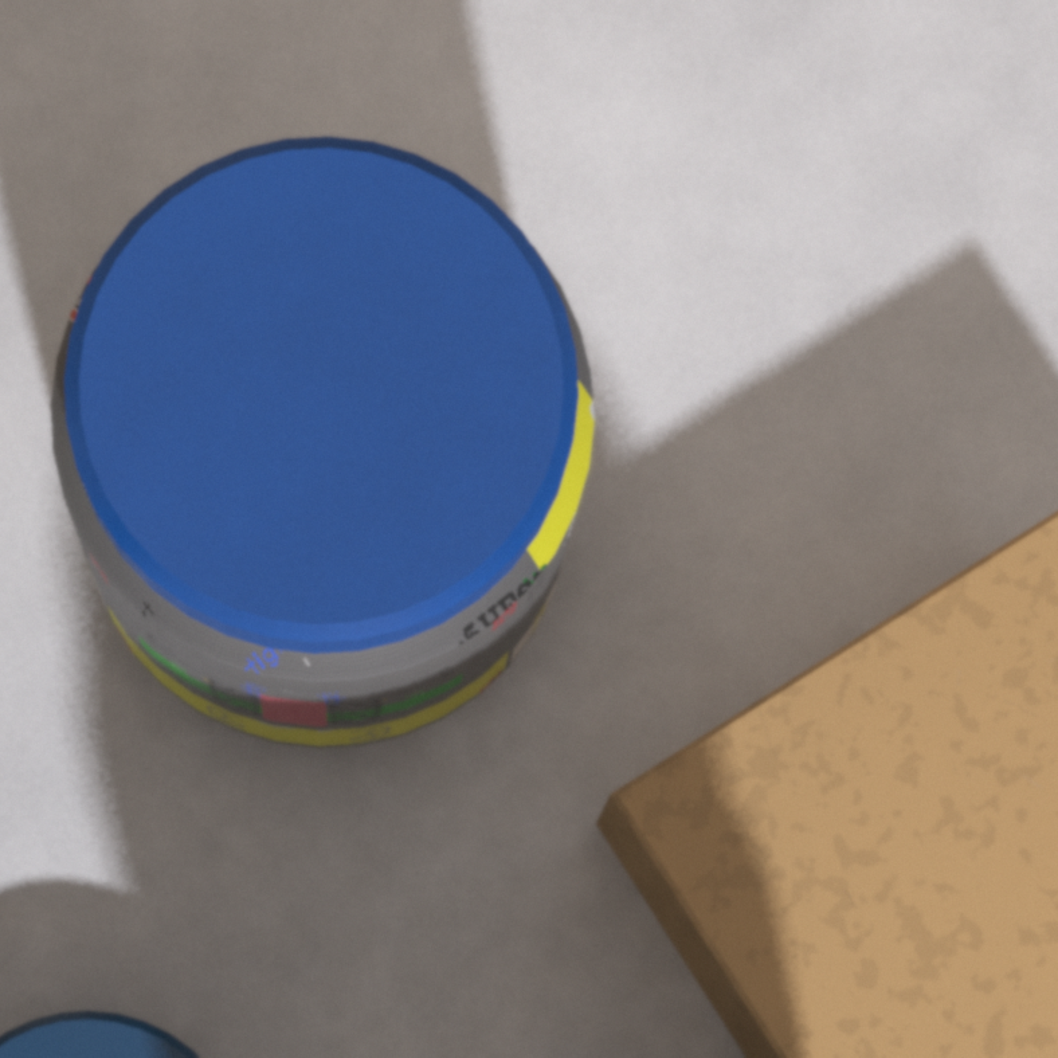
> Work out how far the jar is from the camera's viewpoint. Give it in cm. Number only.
62.2
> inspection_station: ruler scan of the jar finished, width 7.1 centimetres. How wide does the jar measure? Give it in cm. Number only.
7.1
